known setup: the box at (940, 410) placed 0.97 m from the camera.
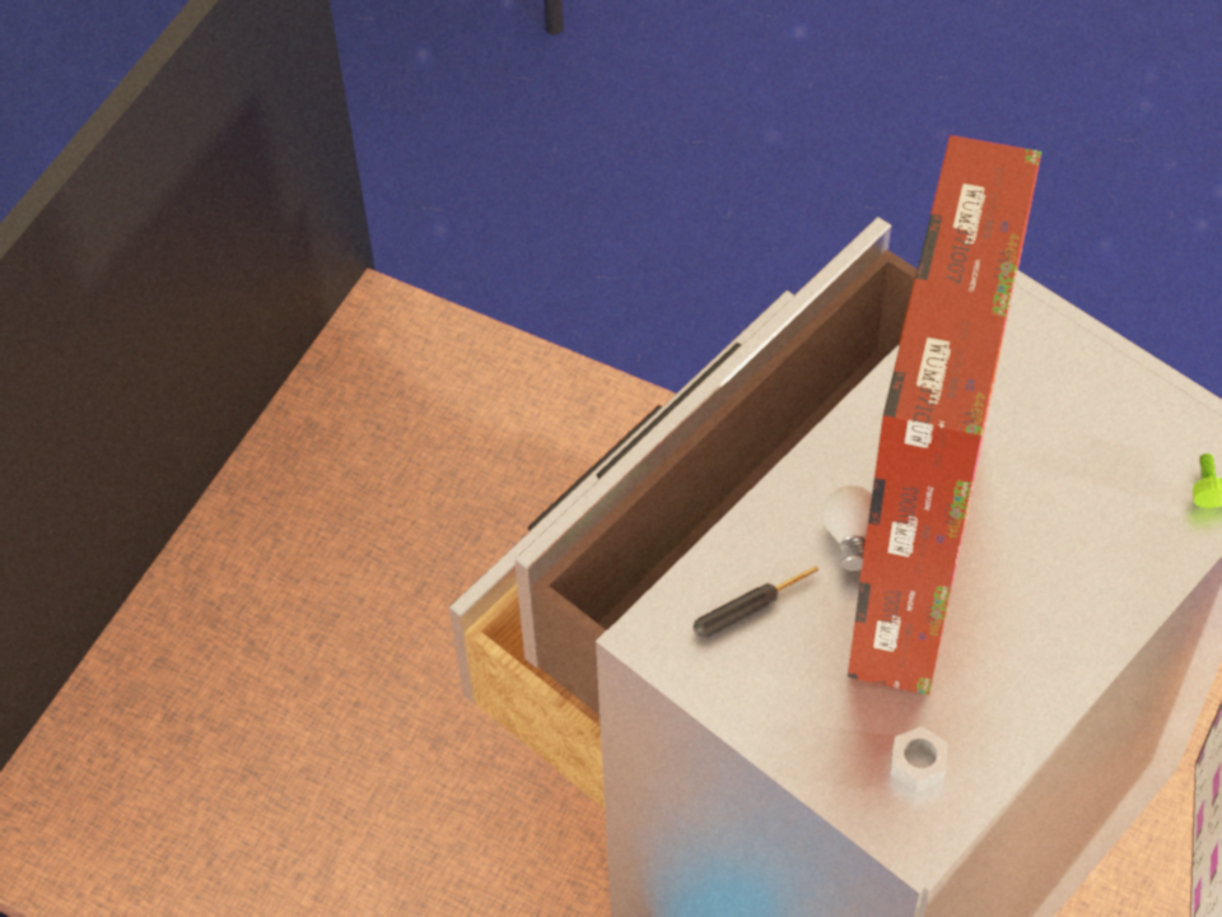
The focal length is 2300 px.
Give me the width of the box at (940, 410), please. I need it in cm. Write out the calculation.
Depth = 97.0 cm (from the question)
Opposite edges: (885, 403), (986, 423)
Span in the image = sqrt((986 - 885)^2 + (423 - 403)^2) = 103 px
Physical span = depth * span in the image / focal length = 97.0 * 103 / 2300 = 4.3 cm
